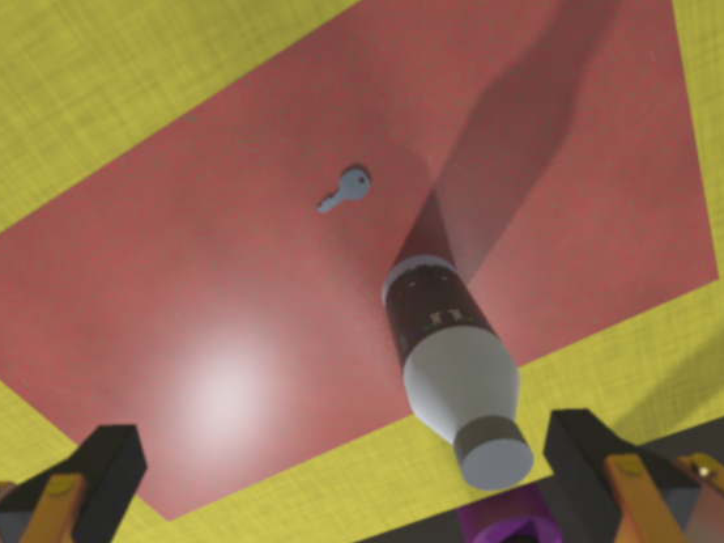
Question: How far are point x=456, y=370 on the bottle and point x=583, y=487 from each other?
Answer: Just about 10.9 cm.

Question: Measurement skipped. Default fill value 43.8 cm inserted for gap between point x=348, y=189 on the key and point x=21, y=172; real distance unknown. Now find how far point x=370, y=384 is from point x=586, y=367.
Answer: Around 17.5 cm.

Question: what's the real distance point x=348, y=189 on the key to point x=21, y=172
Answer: That's roughly 19.9 cm.

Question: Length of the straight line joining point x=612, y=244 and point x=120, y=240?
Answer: Around 33.4 cm.

